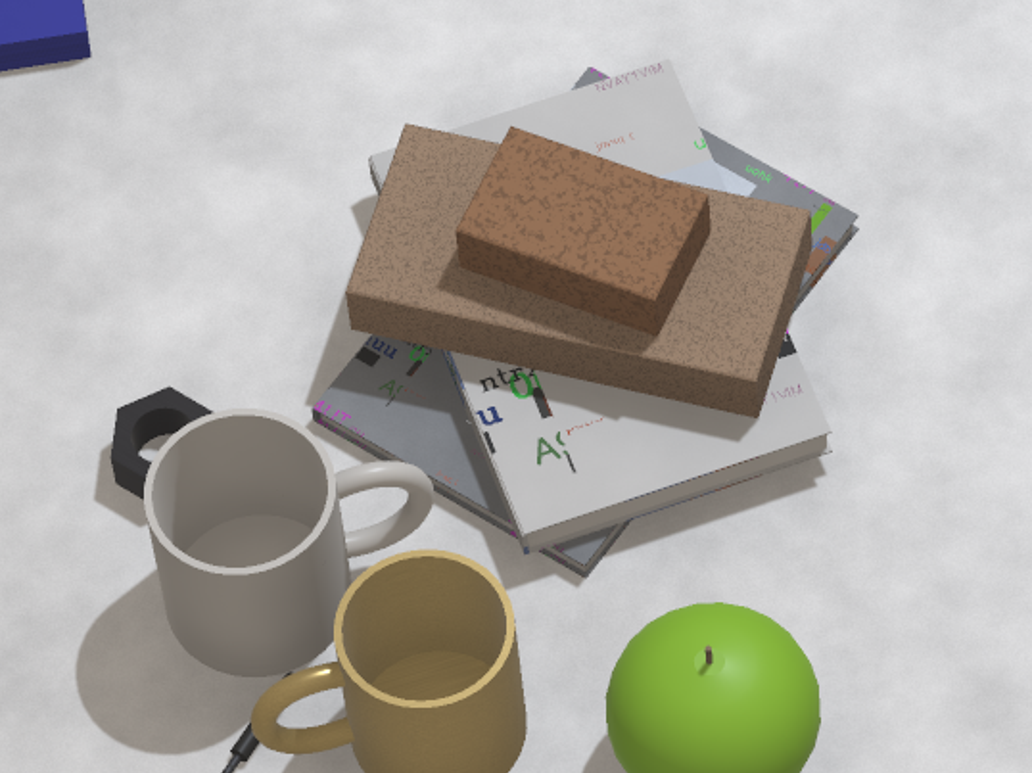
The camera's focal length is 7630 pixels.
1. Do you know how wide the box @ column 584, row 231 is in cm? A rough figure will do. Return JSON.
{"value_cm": 6}
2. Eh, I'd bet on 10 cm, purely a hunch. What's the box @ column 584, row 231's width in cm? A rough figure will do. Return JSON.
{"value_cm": 6}
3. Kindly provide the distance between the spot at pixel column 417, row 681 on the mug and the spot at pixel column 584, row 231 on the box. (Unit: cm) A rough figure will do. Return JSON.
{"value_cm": 18}
